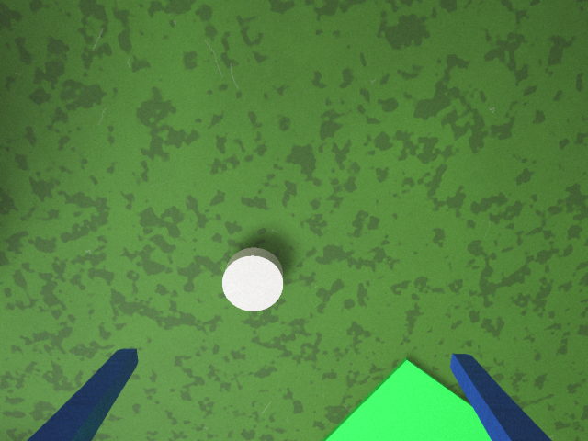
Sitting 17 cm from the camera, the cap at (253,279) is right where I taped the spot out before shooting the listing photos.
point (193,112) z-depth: 16 cm.
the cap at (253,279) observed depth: 17 cm.
